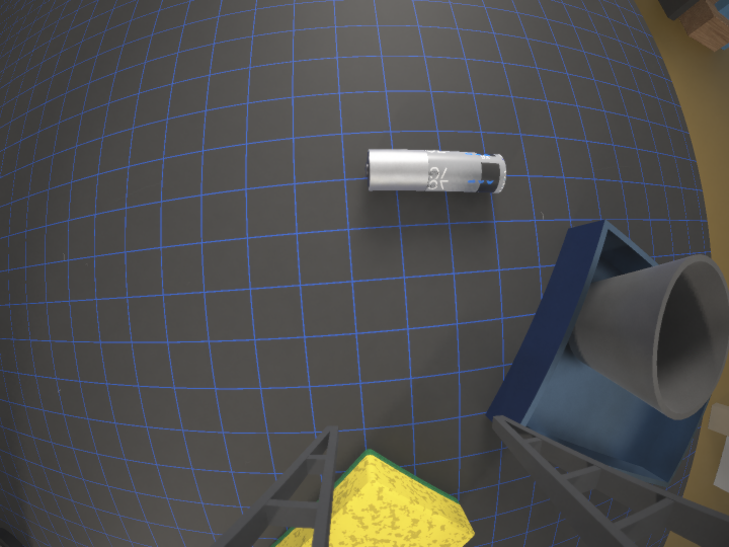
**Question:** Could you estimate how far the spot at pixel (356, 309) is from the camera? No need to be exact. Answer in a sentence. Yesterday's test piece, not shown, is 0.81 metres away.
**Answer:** That's 0.18 metres.

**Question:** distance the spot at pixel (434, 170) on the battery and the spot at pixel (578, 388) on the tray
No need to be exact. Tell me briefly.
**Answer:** Around 0.16 metres.

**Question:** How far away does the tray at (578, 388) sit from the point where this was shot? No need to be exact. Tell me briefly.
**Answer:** Looks like 0.18 metres.

